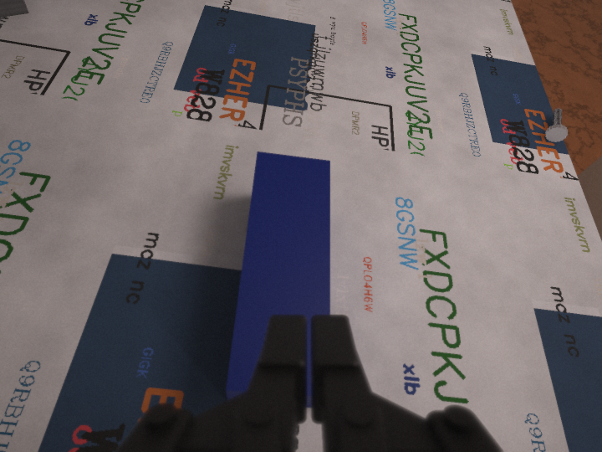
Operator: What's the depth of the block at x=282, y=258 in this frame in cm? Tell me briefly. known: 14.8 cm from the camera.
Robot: The block at x=282, y=258 sits 14.8 cm from the camera.
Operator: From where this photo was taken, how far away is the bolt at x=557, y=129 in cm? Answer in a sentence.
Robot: In camera coordinates, the bolt at x=557, y=129 has a depth of 25 cm.
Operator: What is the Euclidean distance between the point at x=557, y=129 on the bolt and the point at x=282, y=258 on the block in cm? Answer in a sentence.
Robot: In the real scene, the point at x=557, y=129 on the bolt and the point at x=282, y=258 on the block are separated by 21.4 cm, point to point.
